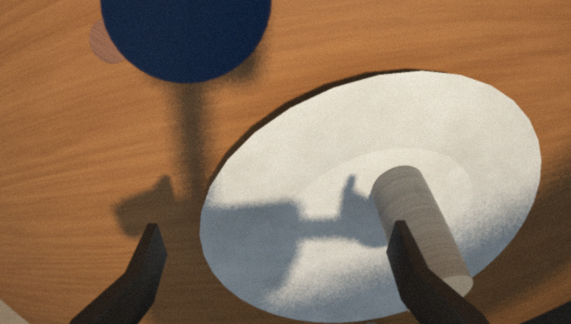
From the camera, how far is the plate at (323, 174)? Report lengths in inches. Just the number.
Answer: 8
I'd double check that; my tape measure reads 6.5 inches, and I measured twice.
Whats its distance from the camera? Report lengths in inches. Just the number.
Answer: 6.5
